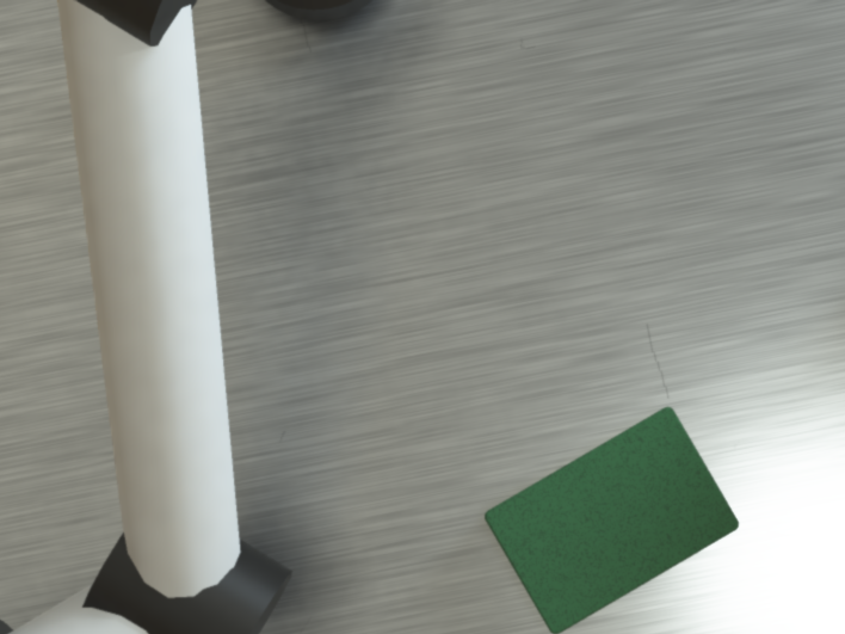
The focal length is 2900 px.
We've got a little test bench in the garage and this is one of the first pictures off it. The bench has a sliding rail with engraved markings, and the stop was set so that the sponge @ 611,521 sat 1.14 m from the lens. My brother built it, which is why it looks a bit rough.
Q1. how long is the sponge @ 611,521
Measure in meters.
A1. 0.09

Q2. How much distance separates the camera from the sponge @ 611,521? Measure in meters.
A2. 1.14

